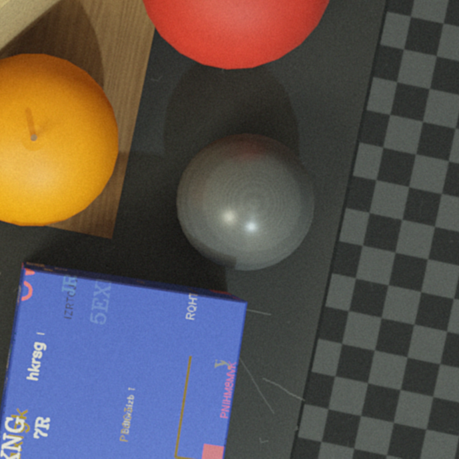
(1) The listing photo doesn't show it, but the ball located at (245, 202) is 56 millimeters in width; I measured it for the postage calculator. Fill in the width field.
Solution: 56 millimeters
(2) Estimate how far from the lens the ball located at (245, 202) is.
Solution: ~766 millimeters
